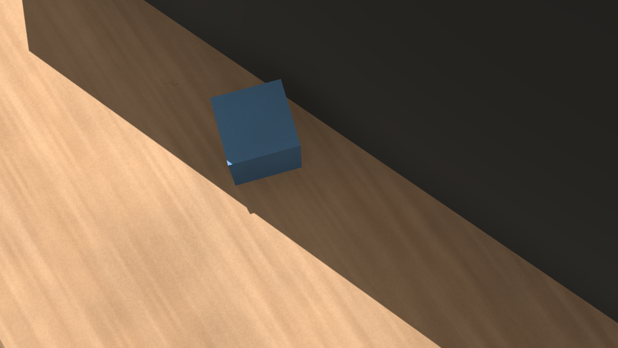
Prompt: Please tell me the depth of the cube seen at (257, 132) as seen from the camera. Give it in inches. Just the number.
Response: 10.9

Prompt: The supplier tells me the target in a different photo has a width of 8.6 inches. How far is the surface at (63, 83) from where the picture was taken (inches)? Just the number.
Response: 12.3

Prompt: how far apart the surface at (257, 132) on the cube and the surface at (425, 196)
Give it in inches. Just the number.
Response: 2.9

